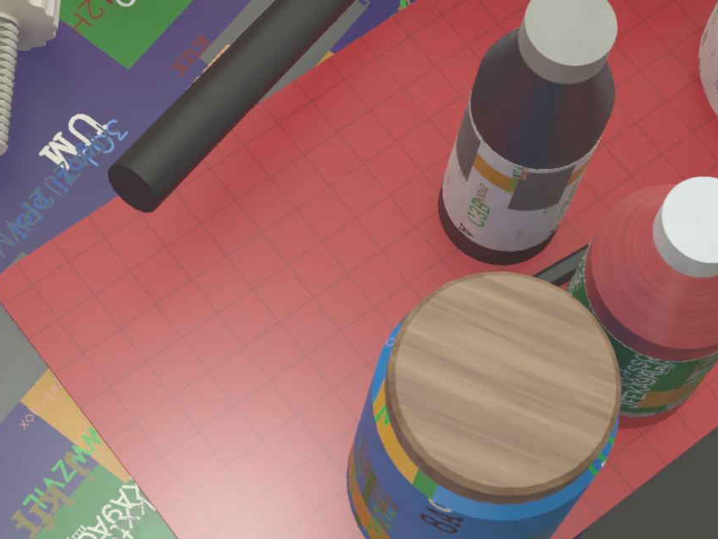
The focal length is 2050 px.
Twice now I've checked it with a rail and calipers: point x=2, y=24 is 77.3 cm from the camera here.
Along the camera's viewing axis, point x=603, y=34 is 65.5 cm out.
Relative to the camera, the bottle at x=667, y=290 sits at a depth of 67.1 cm.
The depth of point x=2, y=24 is 77.3 cm.
